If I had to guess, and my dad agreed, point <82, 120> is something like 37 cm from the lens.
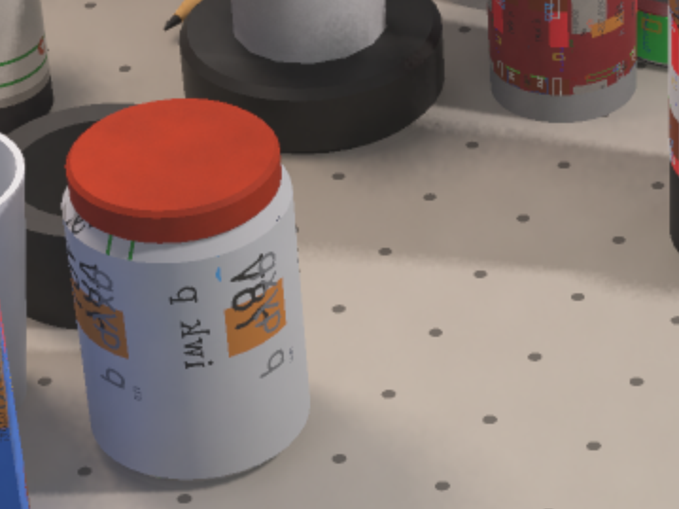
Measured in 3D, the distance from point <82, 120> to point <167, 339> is 20.7 cm.
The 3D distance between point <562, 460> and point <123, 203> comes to 20.7 cm.
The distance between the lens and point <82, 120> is 139.8 cm.
